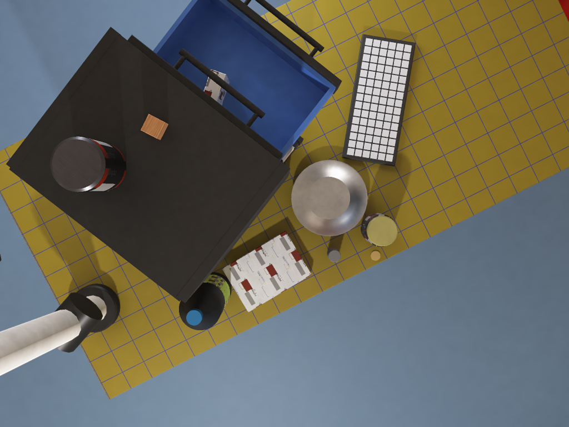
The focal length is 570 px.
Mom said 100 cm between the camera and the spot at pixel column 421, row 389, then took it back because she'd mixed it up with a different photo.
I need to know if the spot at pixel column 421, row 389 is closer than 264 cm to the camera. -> Yes.
